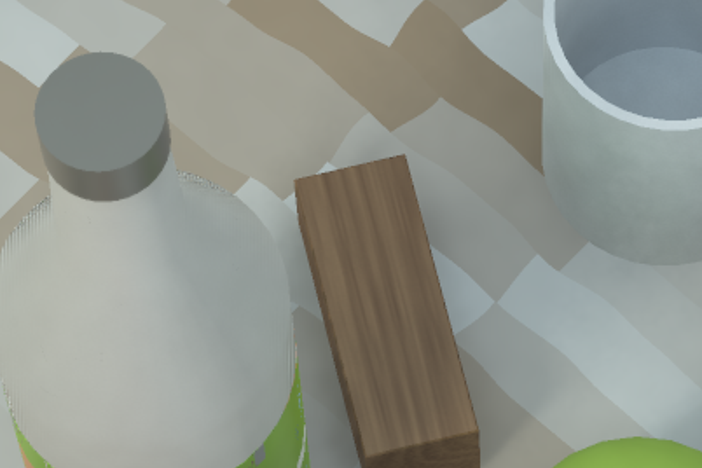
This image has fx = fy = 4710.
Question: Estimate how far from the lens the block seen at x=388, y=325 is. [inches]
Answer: 53 inches

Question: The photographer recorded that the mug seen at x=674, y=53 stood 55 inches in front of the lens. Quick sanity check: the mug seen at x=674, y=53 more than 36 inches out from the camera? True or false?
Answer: true

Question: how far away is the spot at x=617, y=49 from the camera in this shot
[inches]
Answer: 55 inches

